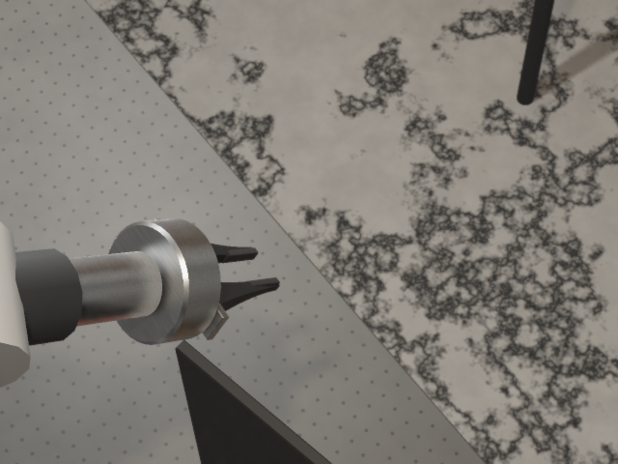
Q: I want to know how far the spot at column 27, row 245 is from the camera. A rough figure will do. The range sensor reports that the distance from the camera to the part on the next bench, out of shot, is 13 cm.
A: It's roughly 151 cm from the lens.
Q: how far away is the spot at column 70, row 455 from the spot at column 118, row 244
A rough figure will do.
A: 43 cm
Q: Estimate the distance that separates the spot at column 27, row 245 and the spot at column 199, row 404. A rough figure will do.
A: Just about 54 cm.
